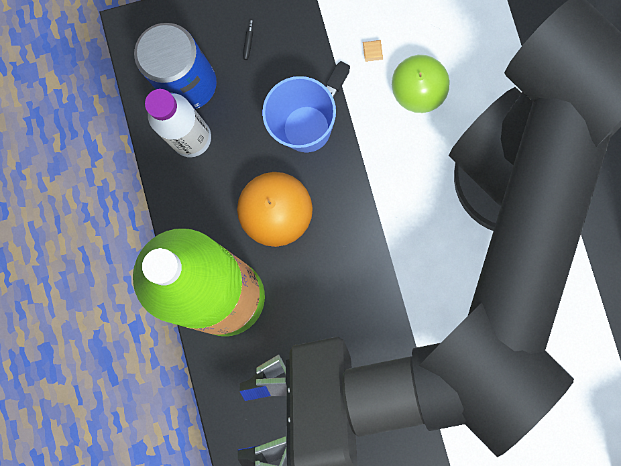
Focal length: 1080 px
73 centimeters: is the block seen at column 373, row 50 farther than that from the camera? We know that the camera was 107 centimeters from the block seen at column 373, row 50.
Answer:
yes
